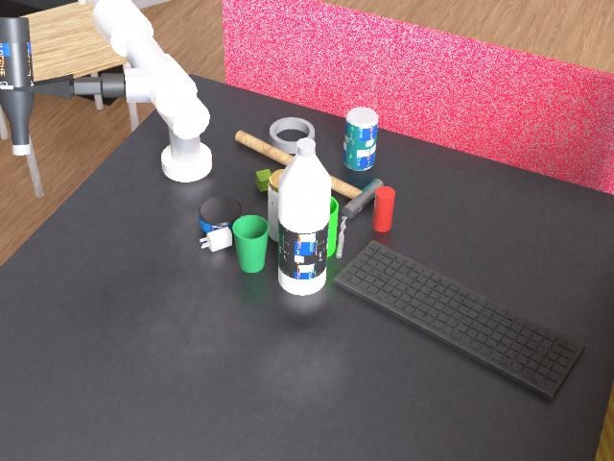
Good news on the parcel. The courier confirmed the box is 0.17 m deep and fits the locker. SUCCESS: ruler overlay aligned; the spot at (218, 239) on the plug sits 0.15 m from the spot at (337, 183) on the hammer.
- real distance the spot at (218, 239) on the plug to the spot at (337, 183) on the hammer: 0.15 m.
